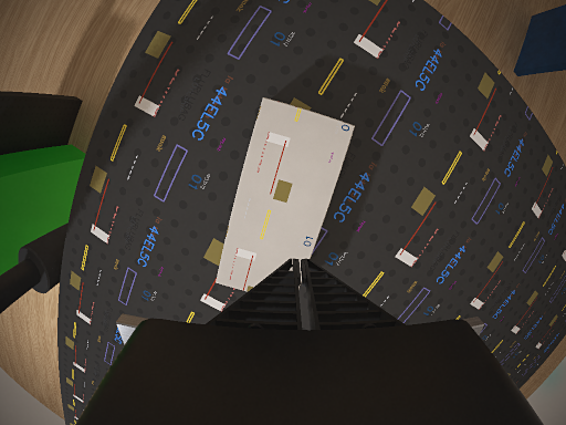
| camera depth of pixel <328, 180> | 252 millimetres. |
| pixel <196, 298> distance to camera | 337 millimetres. |
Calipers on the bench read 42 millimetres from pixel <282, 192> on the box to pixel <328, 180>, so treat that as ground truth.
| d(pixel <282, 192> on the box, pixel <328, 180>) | 42 millimetres. |
